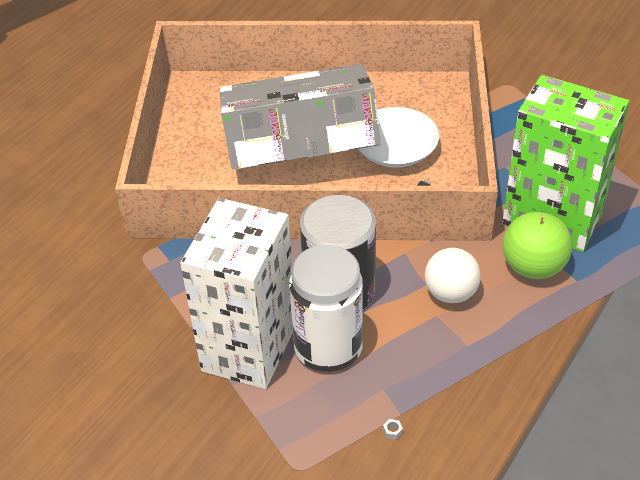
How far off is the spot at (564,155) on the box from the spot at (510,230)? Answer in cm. 9.4 centimeters
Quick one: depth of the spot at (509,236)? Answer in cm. 107.6 centimeters
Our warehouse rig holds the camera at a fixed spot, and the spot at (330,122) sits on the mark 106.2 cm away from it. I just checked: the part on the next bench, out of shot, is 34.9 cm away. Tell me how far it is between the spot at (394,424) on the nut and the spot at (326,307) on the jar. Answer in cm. 12.2 centimeters
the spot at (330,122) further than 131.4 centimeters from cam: no
